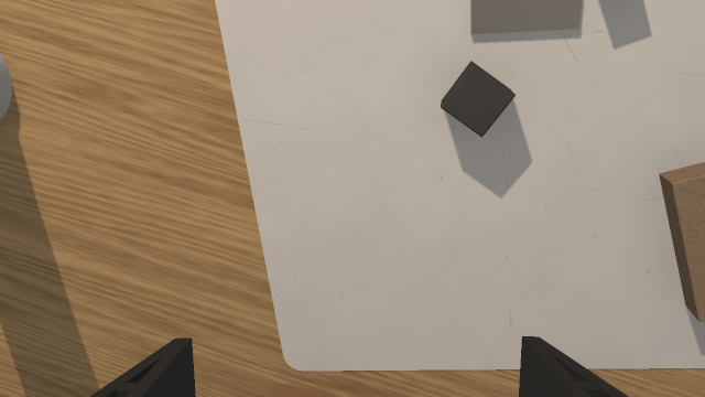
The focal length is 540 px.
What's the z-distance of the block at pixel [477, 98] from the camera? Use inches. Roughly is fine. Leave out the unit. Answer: 14
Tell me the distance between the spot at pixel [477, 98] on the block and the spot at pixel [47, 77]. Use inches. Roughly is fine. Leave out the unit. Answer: 14
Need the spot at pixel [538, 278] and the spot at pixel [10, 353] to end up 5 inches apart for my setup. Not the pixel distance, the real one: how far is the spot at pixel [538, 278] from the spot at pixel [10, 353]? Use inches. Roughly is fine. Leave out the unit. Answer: 20
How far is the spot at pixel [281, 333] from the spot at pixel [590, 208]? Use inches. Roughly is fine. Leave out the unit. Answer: 11
